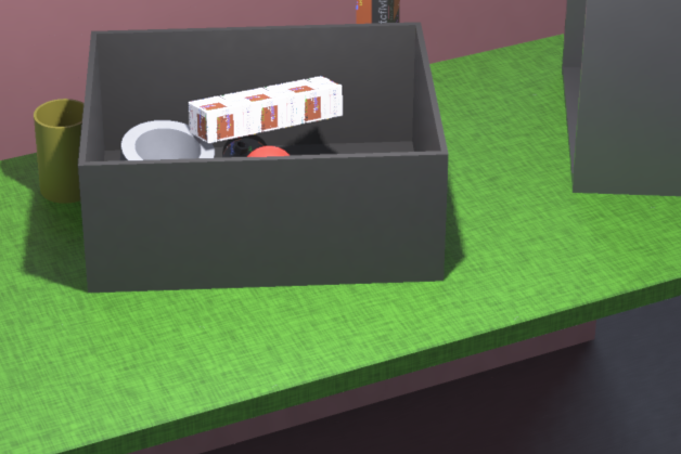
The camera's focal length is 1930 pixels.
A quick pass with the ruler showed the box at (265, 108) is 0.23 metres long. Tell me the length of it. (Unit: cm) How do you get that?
Real size ≈ 23.0 cm (from the question)
So the length is 23.0 cm.
